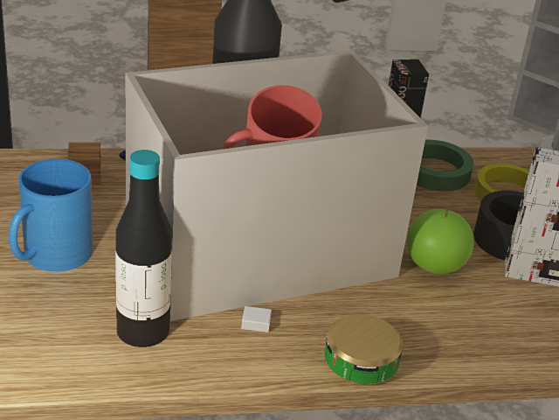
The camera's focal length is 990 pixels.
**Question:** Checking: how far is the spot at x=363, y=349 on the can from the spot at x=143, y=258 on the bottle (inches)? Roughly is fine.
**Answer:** The 3D distance between the spot at x=363, y=349 on the can and the spot at x=143, y=258 on the bottle comes to 10 inches.

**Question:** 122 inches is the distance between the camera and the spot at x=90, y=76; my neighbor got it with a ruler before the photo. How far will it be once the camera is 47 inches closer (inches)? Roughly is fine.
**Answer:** Going by the figure you gave, it's 75 inches.

